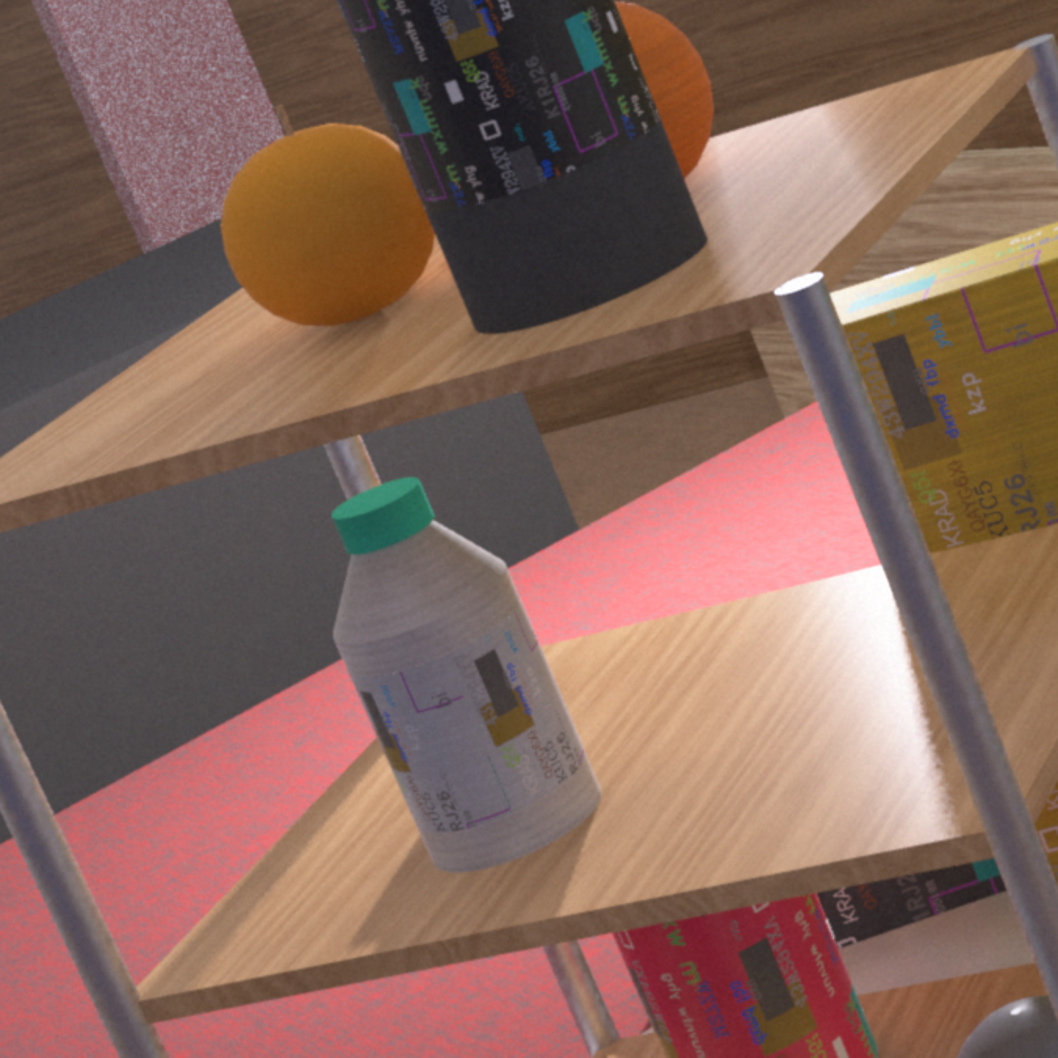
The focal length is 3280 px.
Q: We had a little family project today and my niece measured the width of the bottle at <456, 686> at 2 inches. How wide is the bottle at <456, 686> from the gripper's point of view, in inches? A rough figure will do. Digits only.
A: 2
